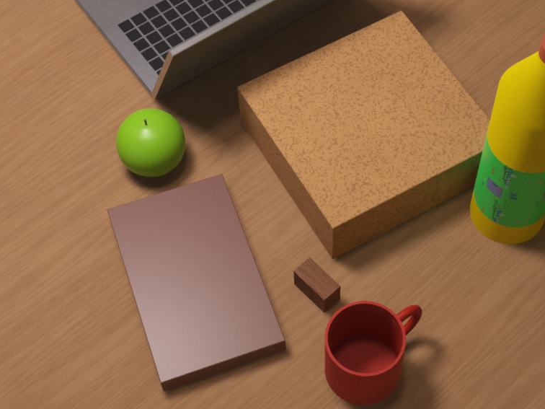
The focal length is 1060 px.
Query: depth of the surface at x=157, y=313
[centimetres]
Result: 116 centimetres
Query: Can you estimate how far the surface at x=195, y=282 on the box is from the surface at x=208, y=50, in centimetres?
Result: 27.1 centimetres
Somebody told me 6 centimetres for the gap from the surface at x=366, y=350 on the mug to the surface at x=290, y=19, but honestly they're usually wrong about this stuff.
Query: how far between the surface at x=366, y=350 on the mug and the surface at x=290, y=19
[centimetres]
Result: 45.6 centimetres
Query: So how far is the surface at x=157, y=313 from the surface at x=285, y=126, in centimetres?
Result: 25.8 centimetres
